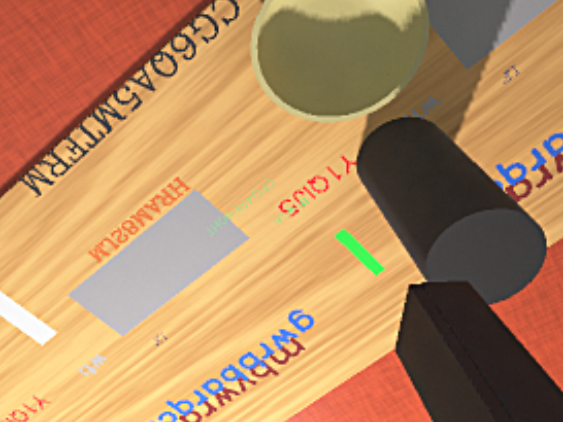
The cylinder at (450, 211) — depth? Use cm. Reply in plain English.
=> Roughly 27.6 centimeters.
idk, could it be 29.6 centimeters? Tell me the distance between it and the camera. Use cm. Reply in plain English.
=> Roughly 27.6 centimeters.
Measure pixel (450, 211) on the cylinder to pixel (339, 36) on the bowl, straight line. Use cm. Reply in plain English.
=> Roughly 9.4 centimeters in a straight line.
